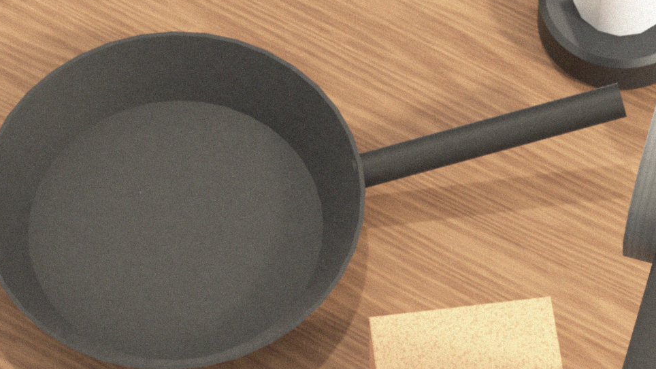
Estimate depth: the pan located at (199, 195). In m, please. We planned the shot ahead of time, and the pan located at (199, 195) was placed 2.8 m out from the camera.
2.8 m
